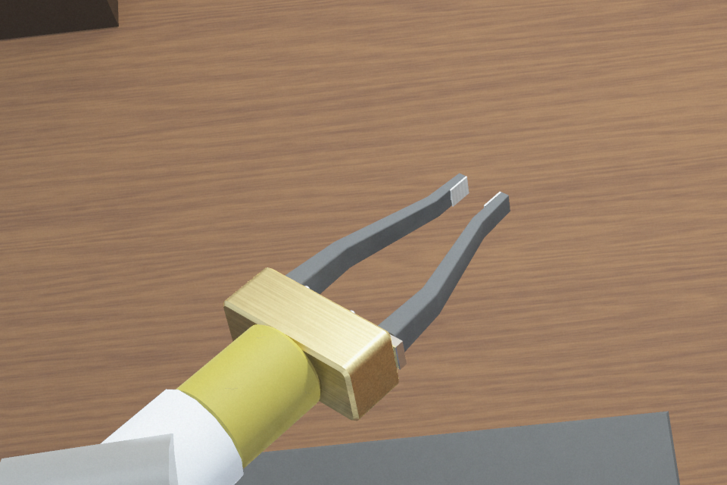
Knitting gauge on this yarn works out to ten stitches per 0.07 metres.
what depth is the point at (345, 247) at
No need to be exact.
~0.9 metres
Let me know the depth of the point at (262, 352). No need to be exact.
~0.82 metres
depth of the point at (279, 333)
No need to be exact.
~0.83 metres
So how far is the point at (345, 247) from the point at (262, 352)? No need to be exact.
~0.11 metres
